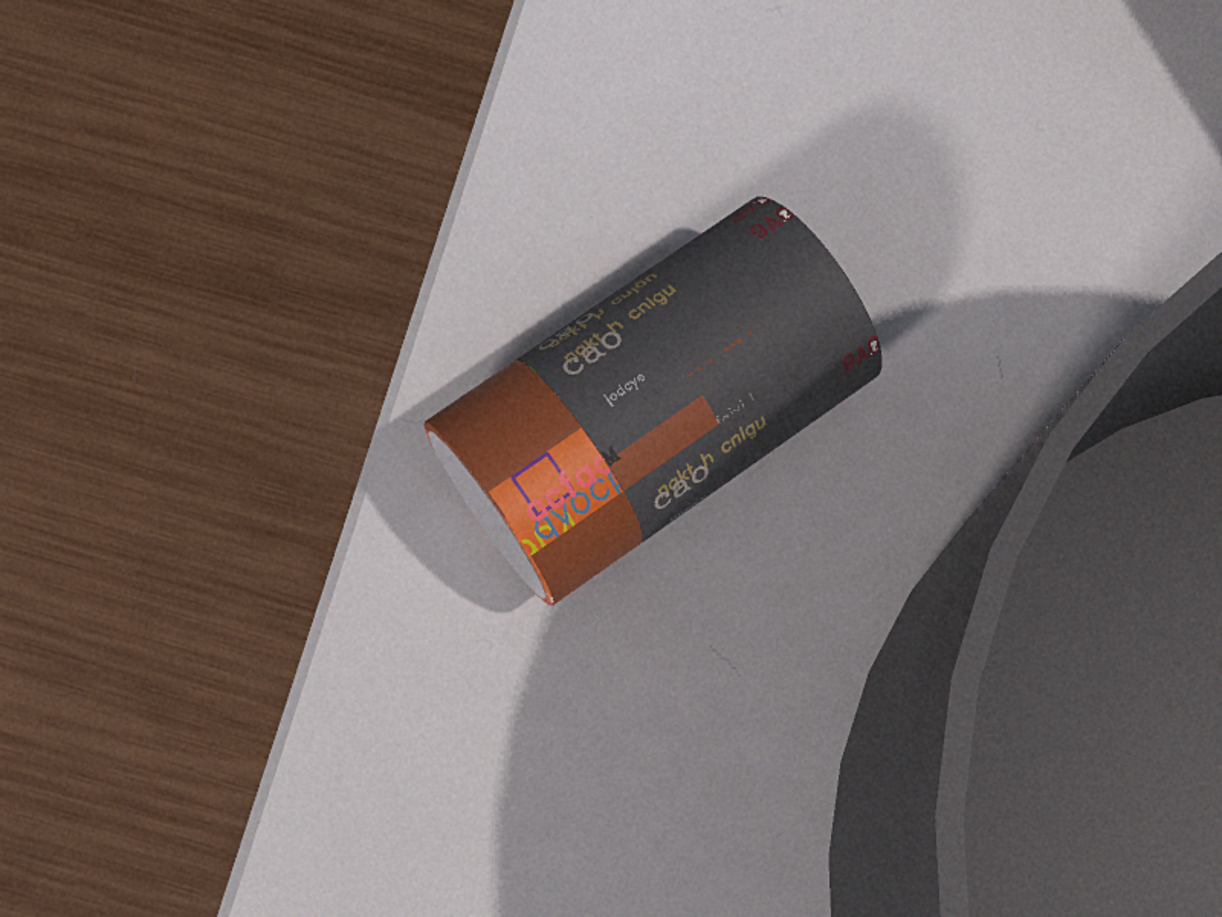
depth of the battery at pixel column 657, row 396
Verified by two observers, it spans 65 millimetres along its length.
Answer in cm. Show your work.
Physical size ~ 6.5 cm (as stated)
Opposite edges: (478, 520), (842, 270)
Size in pixels = sqrt((842 - 478)**2 + (520 - 270)**2) = 442 px
Focal length ~ 2050 px
Depth = focal length * physical size / size in pixels = 2050 * 6.5 / 442 = 30.1 cm
